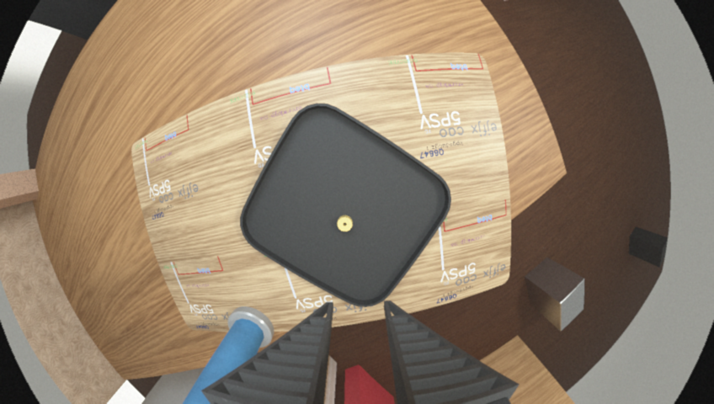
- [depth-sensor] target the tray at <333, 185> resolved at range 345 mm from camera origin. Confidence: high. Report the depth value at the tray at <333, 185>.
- I'll go with the given 345 mm.
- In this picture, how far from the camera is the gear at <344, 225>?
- It's 344 mm away.
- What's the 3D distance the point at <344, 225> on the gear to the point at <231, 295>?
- Straight line: 267 mm.
